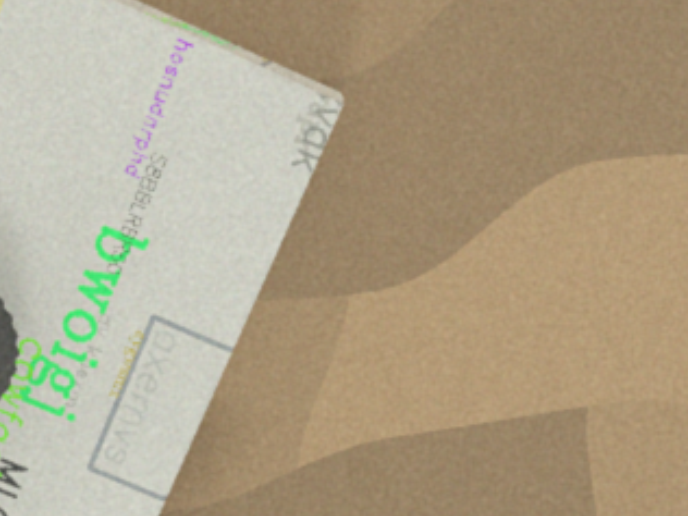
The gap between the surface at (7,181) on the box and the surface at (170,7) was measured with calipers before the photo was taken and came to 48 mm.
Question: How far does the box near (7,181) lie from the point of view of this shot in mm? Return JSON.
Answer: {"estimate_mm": 171}

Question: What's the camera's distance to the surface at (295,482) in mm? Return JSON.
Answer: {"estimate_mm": 215}

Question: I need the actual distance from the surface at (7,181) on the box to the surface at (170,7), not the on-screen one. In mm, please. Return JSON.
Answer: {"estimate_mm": 48}

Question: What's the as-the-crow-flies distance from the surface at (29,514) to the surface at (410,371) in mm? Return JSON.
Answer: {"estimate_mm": 79}

